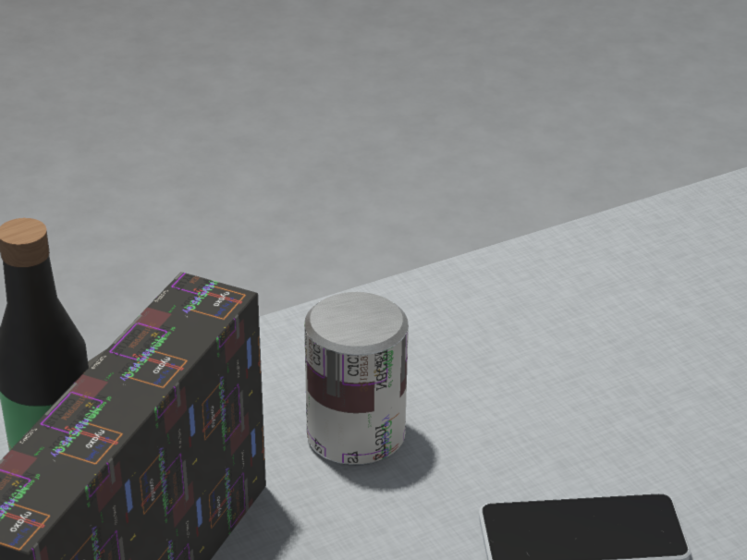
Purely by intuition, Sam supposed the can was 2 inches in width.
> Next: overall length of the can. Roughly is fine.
Along its longest axis, the can measures 5 inches.
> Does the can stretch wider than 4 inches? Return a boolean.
false
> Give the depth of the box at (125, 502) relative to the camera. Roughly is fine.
Relative to the camera, the box at (125, 502) sits at a depth of 40 inches.
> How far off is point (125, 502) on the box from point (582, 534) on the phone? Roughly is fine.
Between point (582, 534) on the phone and point (125, 502) on the box, the distance is 13 inches.
